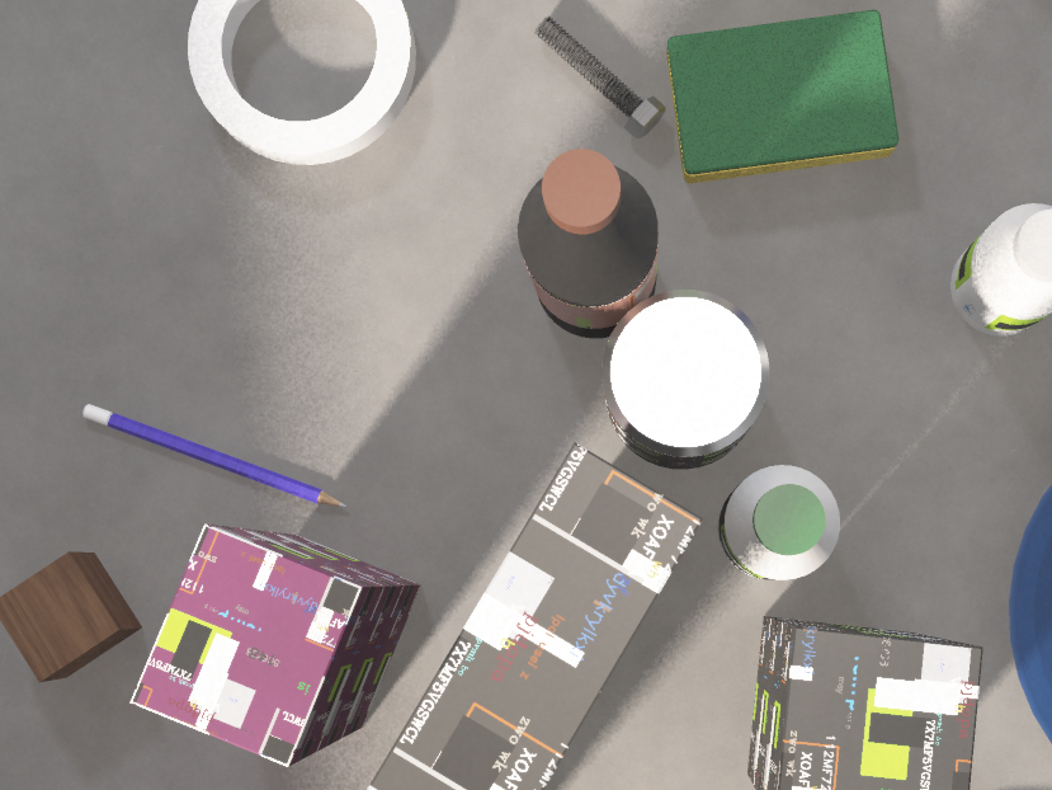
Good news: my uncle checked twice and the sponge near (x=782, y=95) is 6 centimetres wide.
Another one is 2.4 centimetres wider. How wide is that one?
It works out to 8.4 centimetres.

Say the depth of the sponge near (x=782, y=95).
In camera coordinates, the sponge near (x=782, y=95) has a depth of 80.5 centimetres.

